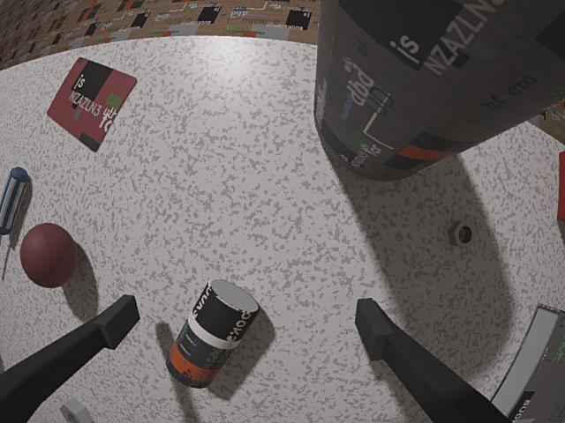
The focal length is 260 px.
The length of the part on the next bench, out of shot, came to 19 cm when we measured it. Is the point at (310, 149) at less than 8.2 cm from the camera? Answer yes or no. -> no
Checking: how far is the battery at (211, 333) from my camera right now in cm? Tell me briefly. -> The depth is 9.7 cm.
